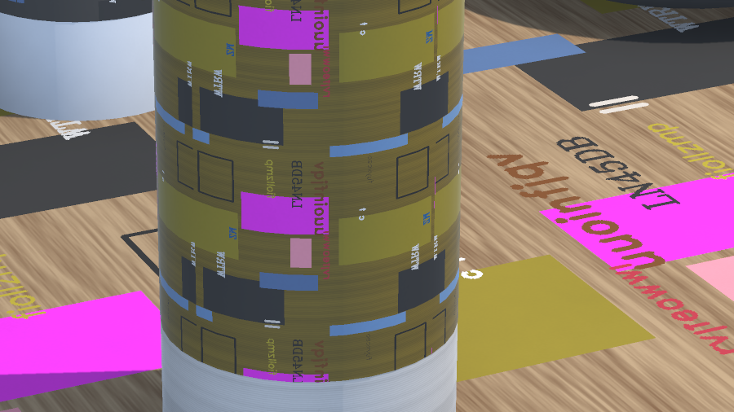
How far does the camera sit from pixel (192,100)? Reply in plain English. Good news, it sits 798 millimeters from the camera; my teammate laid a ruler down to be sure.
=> 798 millimeters from the camera.
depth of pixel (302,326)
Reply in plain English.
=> Depth: 812 millimeters.
